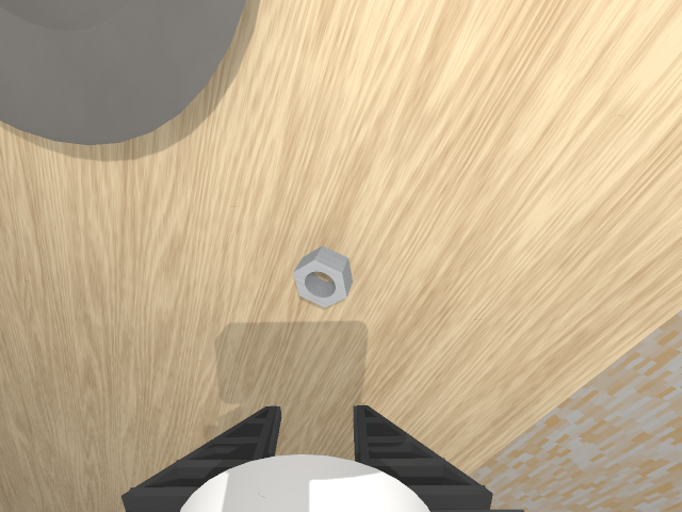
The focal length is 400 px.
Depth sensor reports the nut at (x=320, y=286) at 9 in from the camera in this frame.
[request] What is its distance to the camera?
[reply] 9 in
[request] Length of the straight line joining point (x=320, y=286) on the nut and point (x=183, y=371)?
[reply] 7 in
